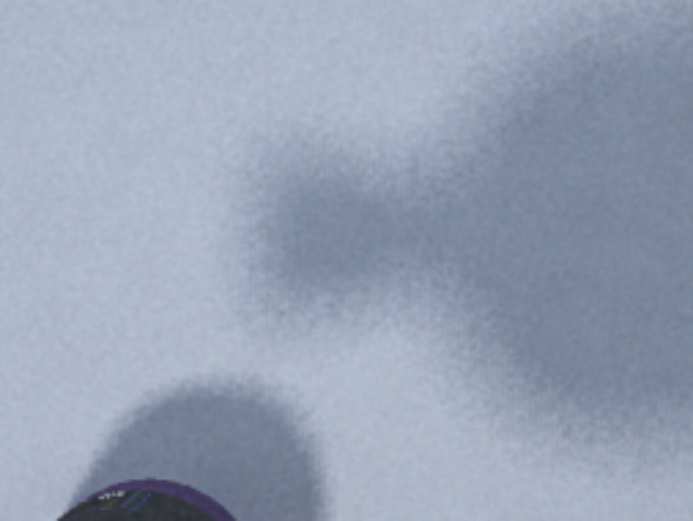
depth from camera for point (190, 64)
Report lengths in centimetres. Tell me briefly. Close to 27.4 cm.
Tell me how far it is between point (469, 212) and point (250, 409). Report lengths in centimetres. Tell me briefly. Somewhere around 6.1 cm.
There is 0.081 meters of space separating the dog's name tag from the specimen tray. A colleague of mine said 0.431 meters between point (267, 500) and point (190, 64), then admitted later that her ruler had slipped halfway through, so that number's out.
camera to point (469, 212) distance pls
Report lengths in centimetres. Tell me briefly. 27.3 cm, roughly.
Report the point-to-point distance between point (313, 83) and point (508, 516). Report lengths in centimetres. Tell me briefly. Approximately 9.8 cm.
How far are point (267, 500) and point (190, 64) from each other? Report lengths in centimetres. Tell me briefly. Somewhere around 9.1 cm.
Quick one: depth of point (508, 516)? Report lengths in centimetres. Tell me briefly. It's about 27.2 cm away.
